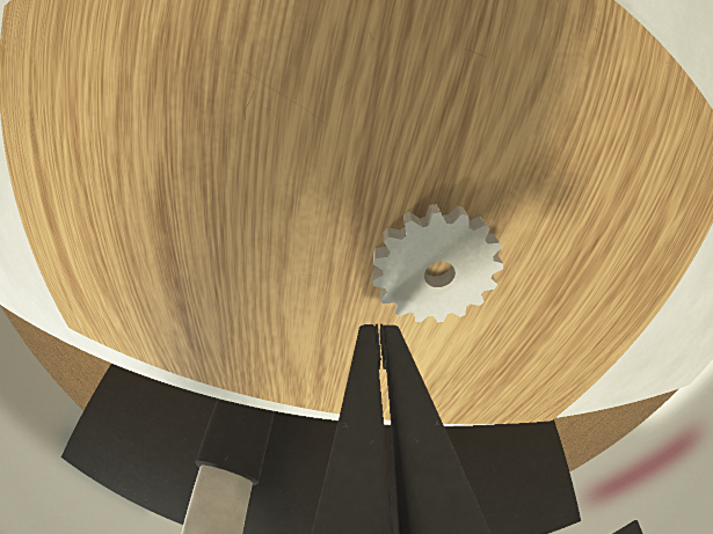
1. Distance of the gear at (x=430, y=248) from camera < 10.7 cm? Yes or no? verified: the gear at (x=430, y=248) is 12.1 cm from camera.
No
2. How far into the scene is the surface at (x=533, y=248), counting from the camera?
Approx. 12.7 cm
